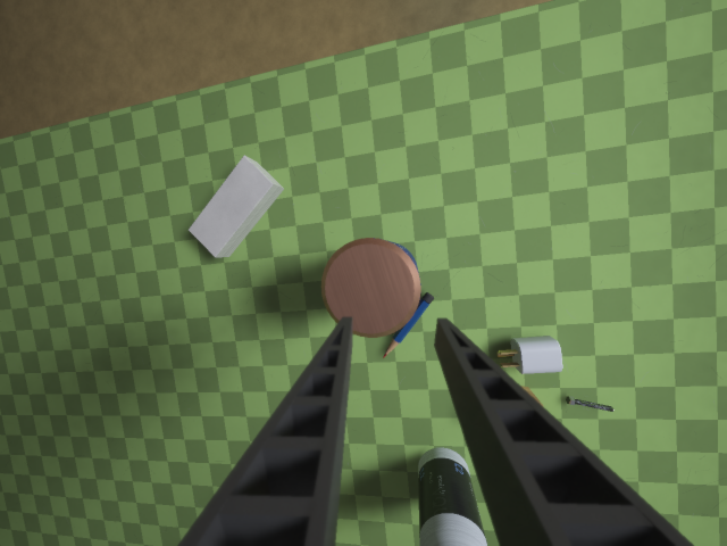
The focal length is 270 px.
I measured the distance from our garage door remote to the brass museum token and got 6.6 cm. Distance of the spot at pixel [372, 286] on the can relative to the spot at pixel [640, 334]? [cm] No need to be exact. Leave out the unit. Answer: 27
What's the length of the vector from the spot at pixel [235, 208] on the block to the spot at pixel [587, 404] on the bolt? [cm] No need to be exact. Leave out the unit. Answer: 40
